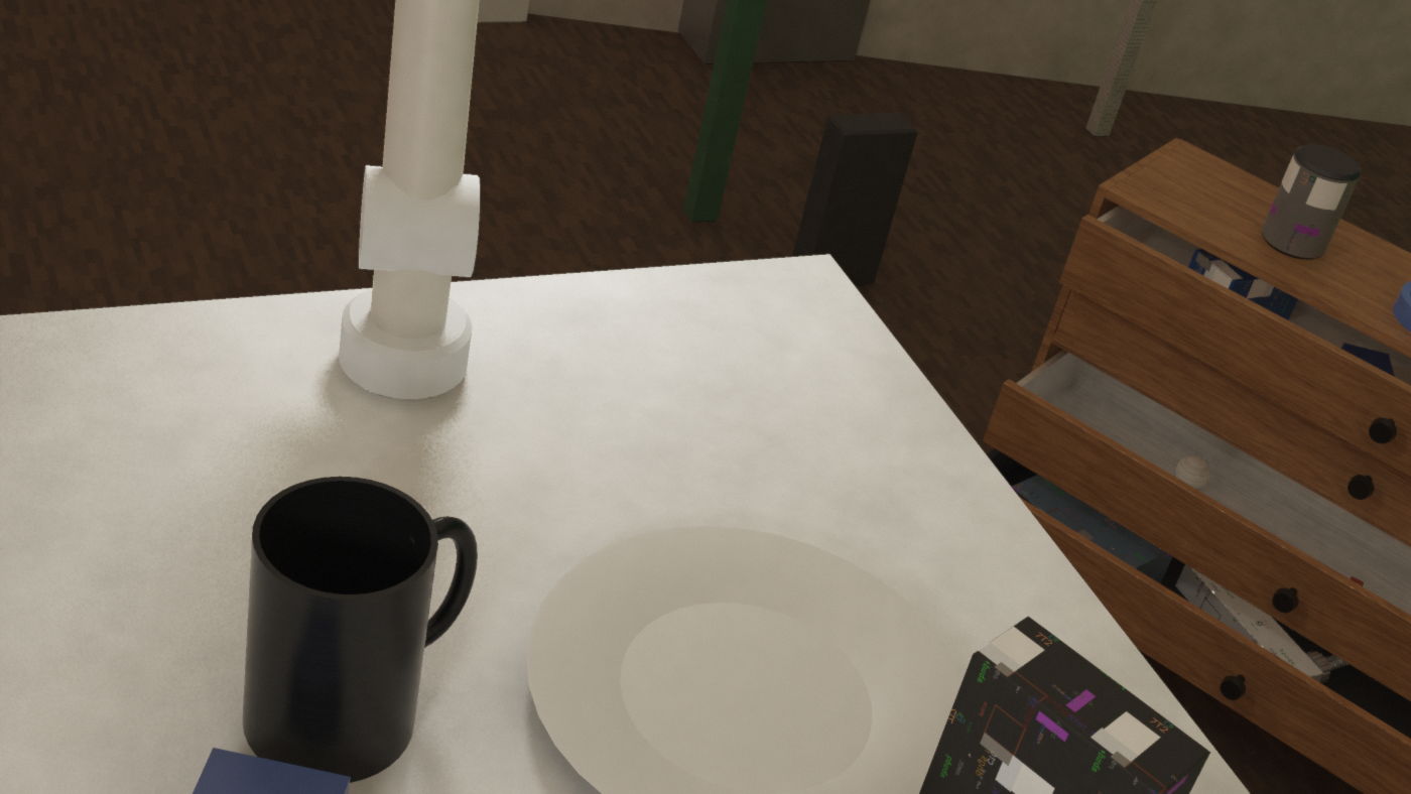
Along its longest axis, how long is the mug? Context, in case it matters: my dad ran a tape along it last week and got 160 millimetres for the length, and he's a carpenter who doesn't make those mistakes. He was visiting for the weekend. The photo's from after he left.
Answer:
160 millimetres
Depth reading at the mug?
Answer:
948 millimetres
